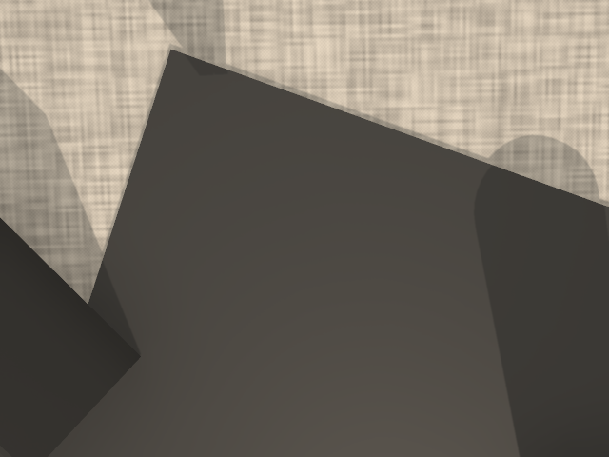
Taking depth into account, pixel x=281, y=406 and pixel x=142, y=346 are 0.069 m apart.
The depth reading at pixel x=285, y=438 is 0.217 m.
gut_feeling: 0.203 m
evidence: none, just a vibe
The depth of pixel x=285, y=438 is 0.217 m.
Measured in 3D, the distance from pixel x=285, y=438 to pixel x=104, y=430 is 0.083 m.
